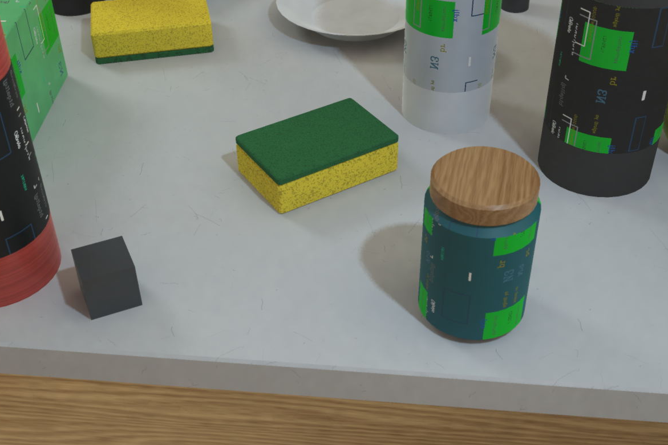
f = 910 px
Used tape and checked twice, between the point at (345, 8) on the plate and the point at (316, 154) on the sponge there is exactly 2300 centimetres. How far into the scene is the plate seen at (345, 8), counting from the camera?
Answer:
Around 95.1 centimetres.
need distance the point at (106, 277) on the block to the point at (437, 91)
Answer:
Close to 31.5 centimetres.
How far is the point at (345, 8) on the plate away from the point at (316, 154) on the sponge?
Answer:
About 31.4 centimetres, going by the photo. Is 2300 centimetres a typo?
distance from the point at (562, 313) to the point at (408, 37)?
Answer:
It's about 26.9 centimetres.
